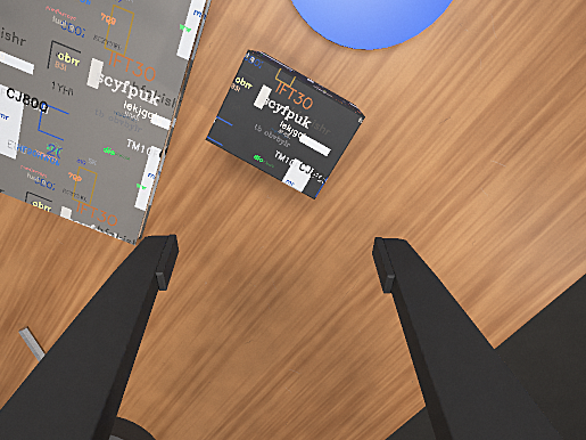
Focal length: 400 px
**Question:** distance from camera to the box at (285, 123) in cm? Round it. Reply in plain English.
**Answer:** It's 19 centimeters away.

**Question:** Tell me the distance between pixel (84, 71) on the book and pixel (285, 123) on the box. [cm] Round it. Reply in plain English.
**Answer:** The distance is about 13 centimeters.

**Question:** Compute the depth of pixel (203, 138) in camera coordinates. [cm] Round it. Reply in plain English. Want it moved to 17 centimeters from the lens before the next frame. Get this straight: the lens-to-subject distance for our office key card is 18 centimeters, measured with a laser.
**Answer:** 25 centimeters or so.

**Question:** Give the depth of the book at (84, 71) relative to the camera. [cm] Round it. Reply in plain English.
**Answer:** I'd estimate 23 centimeters.

